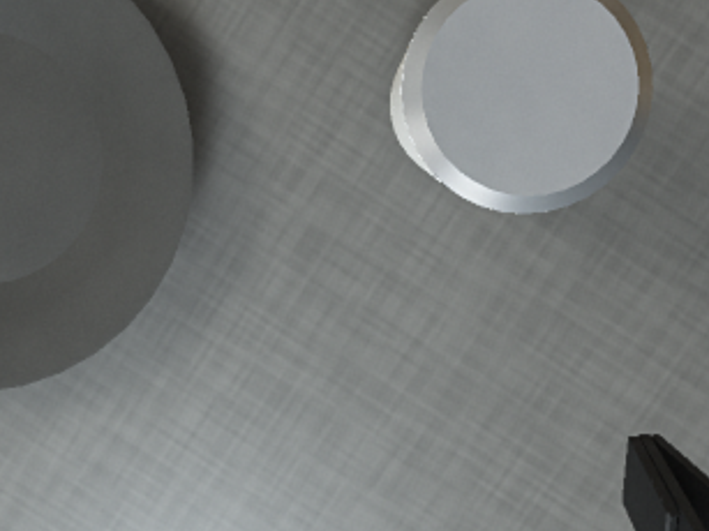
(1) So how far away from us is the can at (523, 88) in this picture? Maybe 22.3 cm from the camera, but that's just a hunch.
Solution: about 21.6 cm
